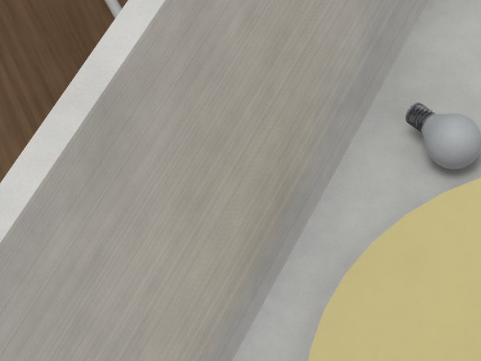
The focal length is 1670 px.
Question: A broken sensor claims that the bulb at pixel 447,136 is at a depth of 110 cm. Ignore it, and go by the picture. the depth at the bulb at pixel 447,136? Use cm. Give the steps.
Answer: Actual size ~ 2.2 cm
Endpoints: (427, 148), (460, 115)
Size in pixels = sqrt((460 - 427)**2 + (148 - 115)**2) = 47 px
Distance = focal length * actual size / size in pixels = 1670 * 2.2 / 47 = 78.2 cm
